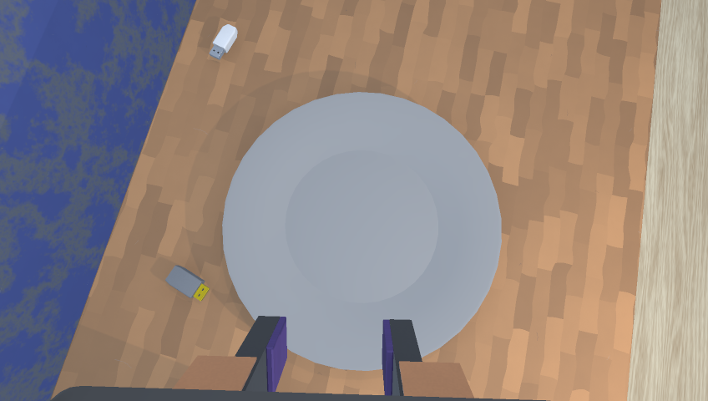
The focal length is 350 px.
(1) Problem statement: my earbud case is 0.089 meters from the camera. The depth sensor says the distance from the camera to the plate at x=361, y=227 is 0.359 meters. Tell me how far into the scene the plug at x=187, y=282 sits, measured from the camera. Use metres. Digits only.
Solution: 0.342
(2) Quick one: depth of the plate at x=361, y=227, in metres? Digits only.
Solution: 0.359
